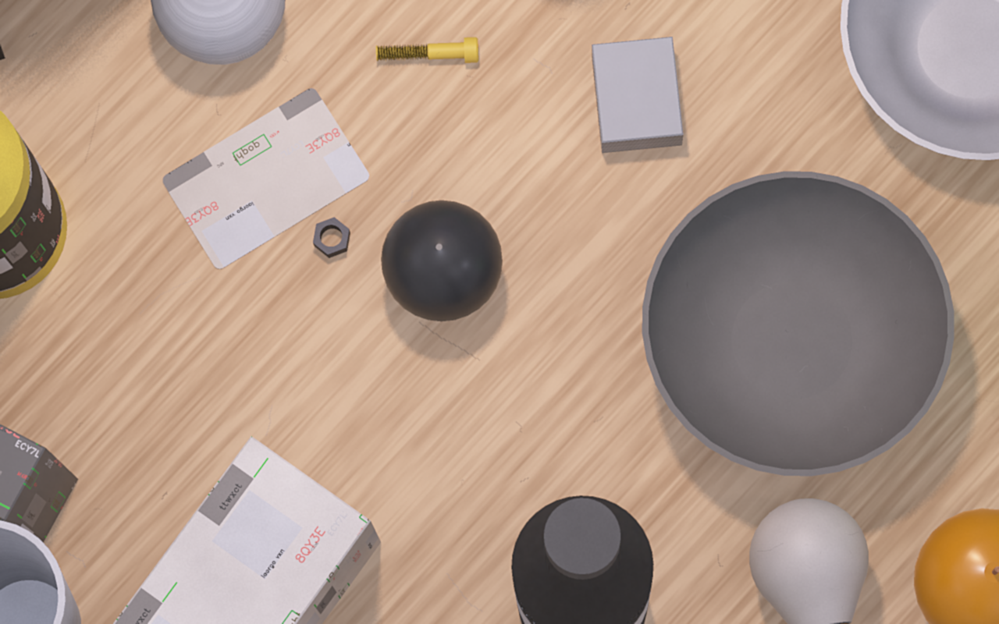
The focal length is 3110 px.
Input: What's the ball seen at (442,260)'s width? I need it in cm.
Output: 6
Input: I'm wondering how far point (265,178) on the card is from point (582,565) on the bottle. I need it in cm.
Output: 35
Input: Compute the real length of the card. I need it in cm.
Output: 9
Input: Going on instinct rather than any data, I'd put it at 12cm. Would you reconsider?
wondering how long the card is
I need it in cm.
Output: 9
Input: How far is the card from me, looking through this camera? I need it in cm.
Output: 149
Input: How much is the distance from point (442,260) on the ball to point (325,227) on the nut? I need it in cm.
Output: 8
